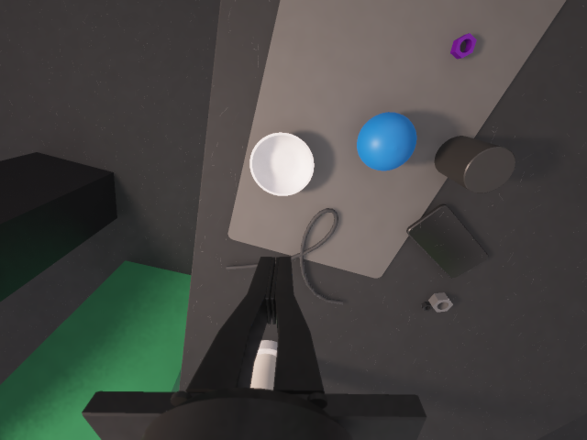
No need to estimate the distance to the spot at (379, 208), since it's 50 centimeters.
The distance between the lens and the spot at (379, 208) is 50 centimeters.
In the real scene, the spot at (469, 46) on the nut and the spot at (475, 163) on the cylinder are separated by 17.6 centimeters, point to point.
